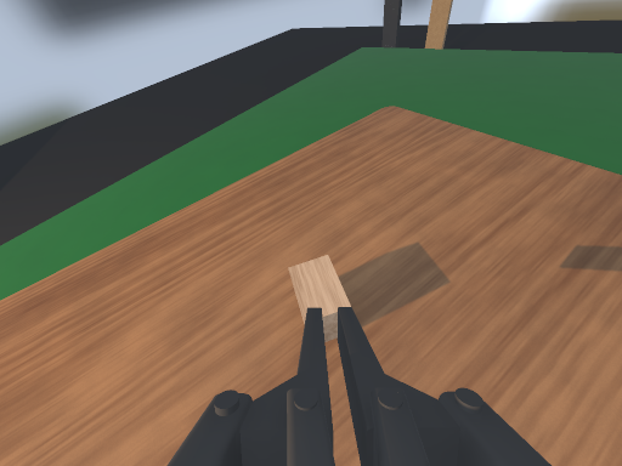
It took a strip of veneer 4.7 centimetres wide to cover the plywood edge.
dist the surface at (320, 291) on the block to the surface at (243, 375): 8.3 centimetres.
